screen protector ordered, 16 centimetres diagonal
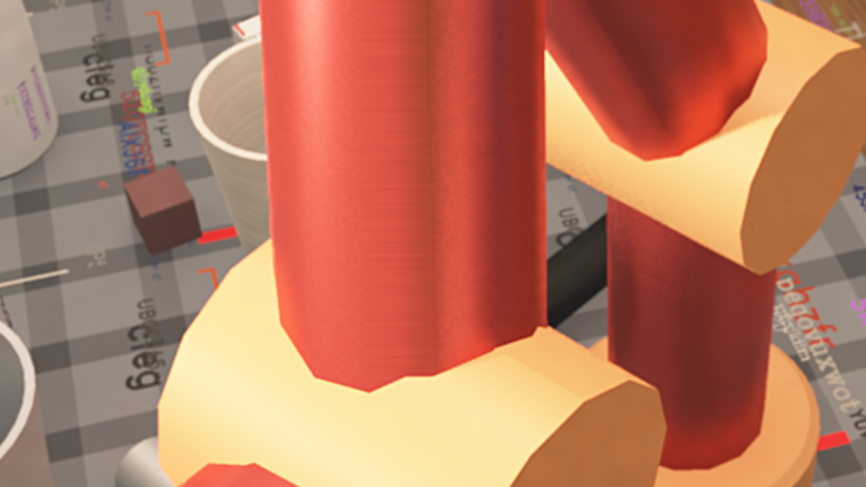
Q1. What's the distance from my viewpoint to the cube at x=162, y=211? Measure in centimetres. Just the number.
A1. 77.6

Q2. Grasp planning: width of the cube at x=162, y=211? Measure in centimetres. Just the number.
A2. 2.7

